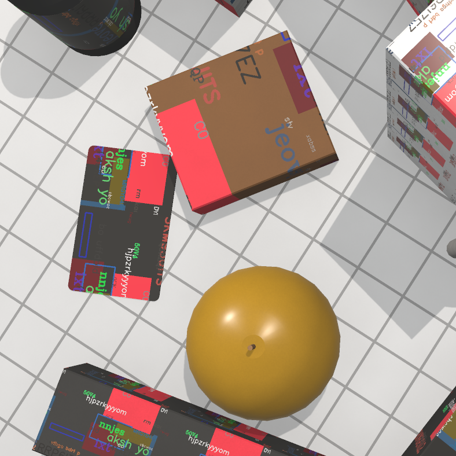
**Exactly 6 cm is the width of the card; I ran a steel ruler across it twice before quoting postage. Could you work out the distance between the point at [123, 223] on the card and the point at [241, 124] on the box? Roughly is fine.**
approximately 11 cm

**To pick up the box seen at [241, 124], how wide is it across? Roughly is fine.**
approximately 10 cm

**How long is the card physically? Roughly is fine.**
approximately 10 cm

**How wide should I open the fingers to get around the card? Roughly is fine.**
6 cm

